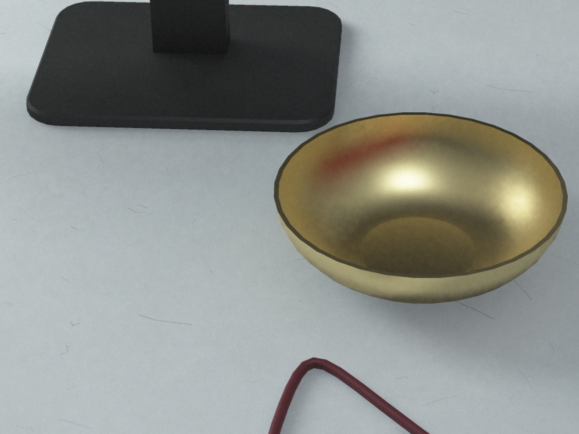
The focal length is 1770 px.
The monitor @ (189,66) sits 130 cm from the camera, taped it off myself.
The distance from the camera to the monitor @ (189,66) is 130 cm.
